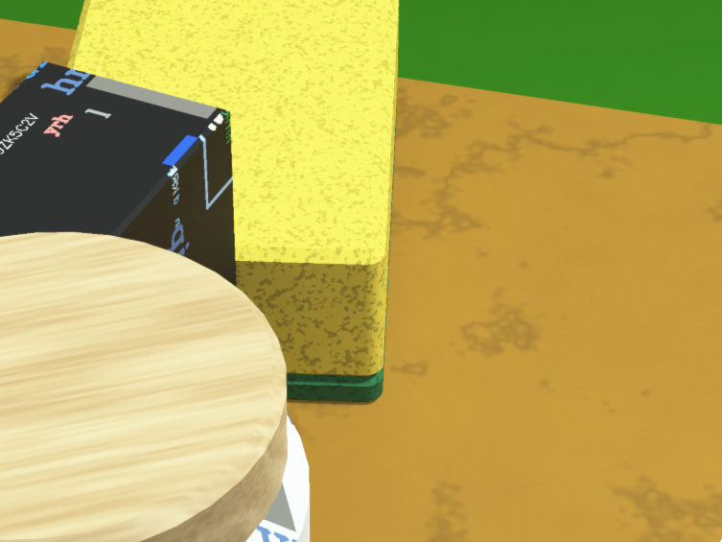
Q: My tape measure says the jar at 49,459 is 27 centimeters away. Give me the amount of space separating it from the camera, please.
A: 27 centimeters
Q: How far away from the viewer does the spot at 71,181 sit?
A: 36.5 centimeters
